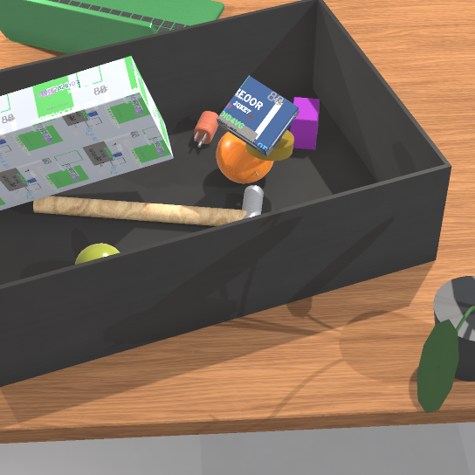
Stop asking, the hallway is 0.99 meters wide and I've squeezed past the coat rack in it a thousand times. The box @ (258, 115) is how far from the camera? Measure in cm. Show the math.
Actual span ≈ 8.5 cm
Edge pixels: (232, 98), (283, 132)
Span in pixels = √((283 − 232)² + (132 − 98)²) = 61 px
Focal length ≈ 1220 px
Depth = focal length × actual span / span in pixels = 1220 × 8.5 / 61 = 170.0 cm
